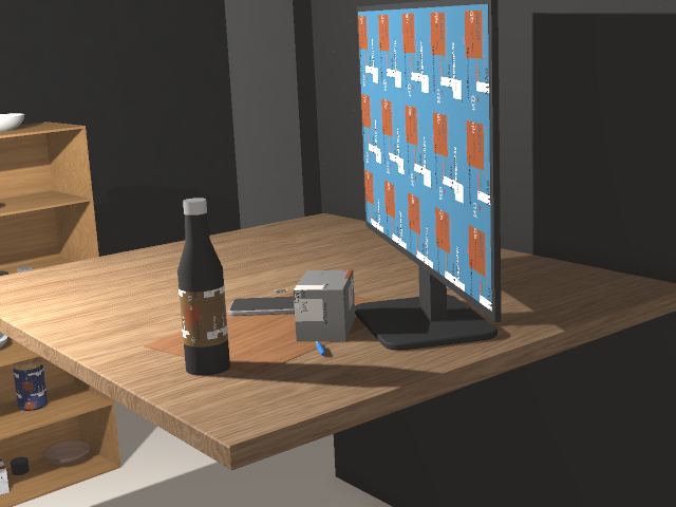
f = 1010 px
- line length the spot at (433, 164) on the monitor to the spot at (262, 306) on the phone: 0.4 m
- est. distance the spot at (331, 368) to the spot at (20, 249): 1.54 m
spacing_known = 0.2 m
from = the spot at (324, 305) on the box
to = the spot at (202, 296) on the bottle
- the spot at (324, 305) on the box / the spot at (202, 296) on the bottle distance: 0.2 m
